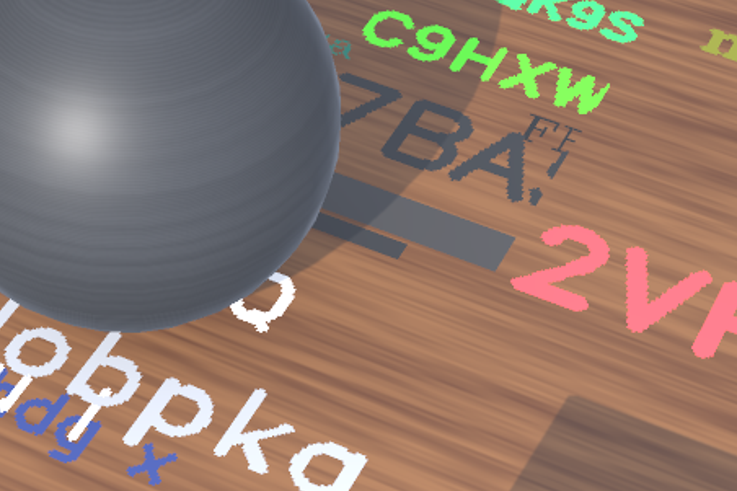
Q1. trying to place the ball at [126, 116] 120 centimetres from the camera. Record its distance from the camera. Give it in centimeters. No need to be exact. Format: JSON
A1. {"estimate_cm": 26}

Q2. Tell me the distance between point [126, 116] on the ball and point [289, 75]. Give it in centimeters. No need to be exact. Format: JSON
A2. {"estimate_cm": 2}

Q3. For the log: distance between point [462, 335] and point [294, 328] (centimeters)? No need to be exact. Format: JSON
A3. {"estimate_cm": 2}

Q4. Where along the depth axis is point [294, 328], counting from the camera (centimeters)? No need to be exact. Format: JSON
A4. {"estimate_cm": 30}

